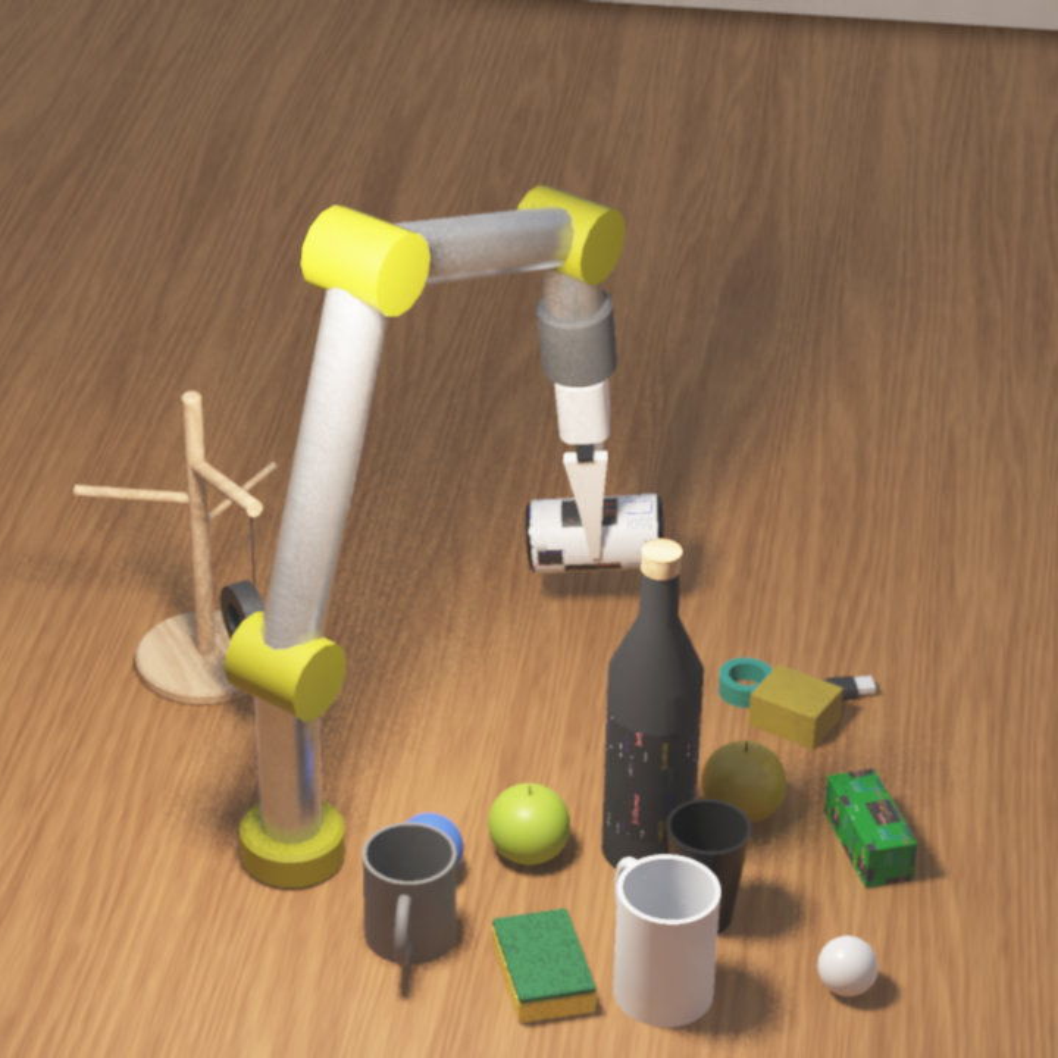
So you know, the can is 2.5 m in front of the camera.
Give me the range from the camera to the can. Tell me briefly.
2.5 m.
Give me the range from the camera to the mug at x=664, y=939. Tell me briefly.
2.1 m from the camera.
